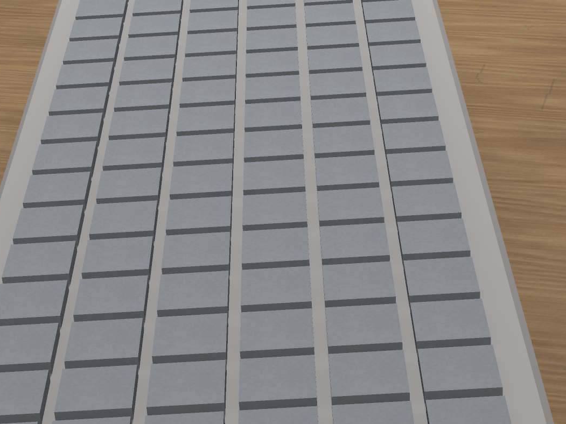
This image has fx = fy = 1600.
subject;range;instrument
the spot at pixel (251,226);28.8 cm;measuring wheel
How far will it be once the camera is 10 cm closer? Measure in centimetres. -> 18.8 cm
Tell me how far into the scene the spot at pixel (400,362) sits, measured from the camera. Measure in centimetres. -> 24.6 cm
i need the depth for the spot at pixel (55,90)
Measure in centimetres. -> 34.7 cm
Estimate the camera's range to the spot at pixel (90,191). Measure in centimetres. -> 30.8 cm
